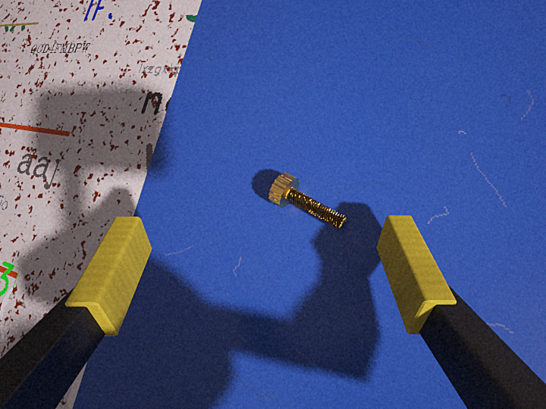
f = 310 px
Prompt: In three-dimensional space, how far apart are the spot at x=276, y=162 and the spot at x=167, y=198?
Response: Somewhere around 61 mm.

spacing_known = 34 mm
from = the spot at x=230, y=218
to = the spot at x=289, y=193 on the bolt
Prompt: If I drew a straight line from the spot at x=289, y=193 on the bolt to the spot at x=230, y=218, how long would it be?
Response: It comes to 34 mm.

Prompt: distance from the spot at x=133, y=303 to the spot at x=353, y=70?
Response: 154 mm

